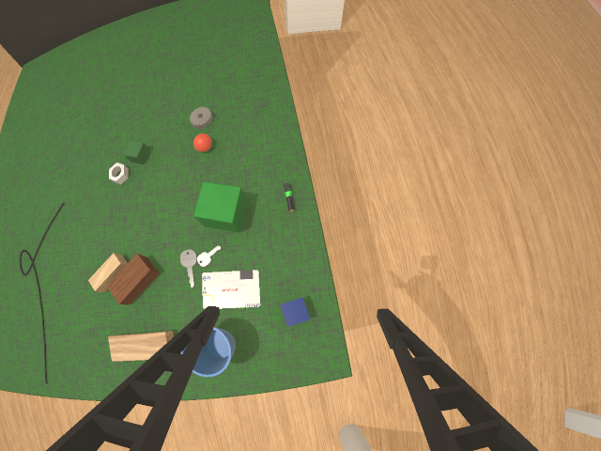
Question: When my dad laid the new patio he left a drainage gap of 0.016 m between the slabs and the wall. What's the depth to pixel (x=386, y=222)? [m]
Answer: Around 1.235 m.

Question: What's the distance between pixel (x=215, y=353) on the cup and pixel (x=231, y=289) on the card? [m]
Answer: Approximately 0.098 m.

